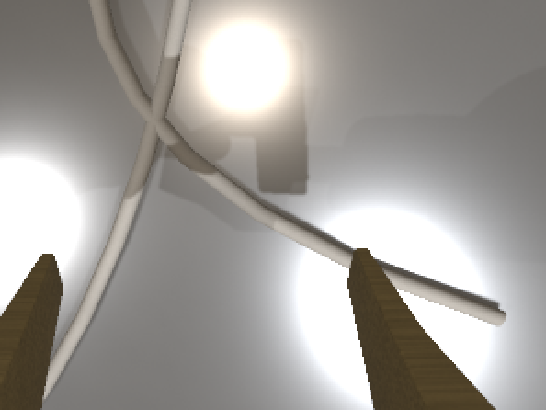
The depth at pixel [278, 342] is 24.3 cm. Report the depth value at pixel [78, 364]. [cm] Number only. 24.3
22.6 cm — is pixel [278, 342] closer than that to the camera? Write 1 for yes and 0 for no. 0
